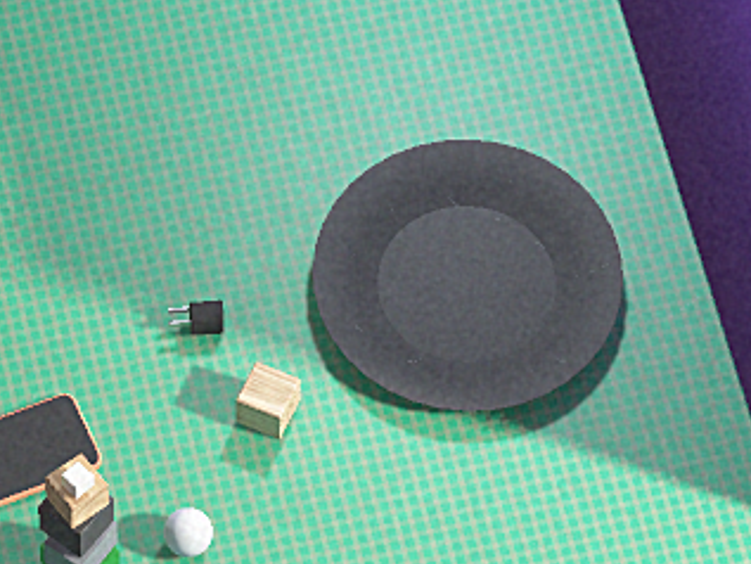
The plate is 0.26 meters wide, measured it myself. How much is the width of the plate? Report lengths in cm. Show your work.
Physical span ≈ 26.0 cm, as given
So the width is 26.0 cm.
